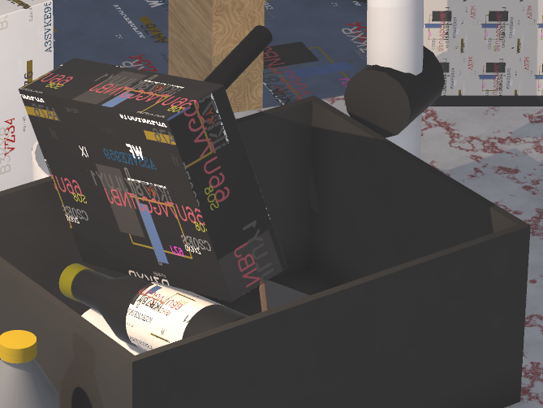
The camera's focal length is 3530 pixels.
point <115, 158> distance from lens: 2.85 m.
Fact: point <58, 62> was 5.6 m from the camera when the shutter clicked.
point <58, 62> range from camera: 5.6 m.
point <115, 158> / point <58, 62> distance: 2.75 m.
